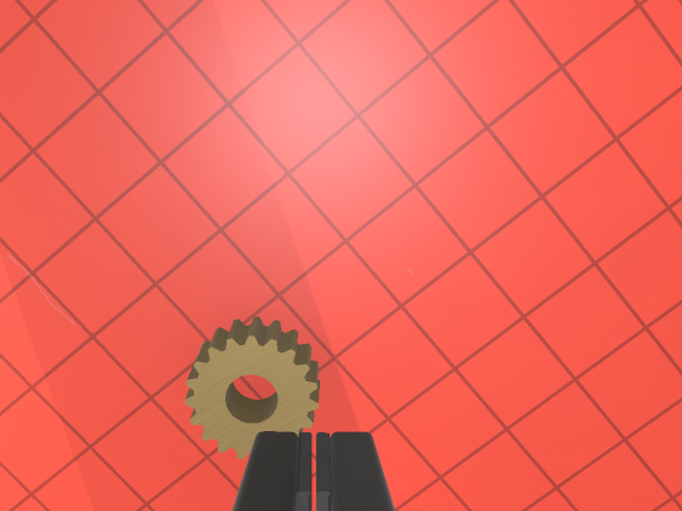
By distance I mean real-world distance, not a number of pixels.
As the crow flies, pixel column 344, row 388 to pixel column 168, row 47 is 10.9 cm.
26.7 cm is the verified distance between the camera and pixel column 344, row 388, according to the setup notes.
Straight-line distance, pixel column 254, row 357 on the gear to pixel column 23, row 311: 7.1 cm.
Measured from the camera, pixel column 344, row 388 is 26.7 cm away.
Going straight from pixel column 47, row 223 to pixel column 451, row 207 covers 11.3 cm.
